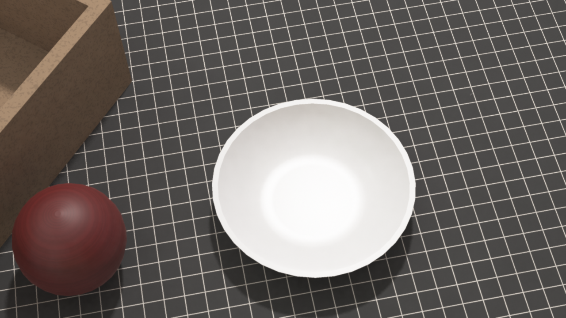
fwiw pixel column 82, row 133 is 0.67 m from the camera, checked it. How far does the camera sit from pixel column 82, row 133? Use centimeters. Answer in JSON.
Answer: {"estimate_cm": 67}
